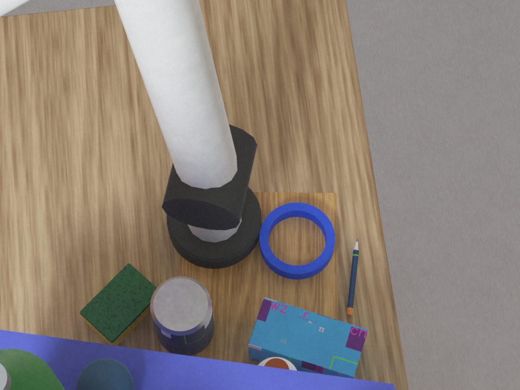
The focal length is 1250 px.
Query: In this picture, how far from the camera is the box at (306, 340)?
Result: 1.5 meters
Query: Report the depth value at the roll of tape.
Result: 1.6 meters
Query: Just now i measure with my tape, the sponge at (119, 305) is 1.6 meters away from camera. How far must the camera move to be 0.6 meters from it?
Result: 1 meter
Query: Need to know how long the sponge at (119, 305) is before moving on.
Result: 0.1 meters
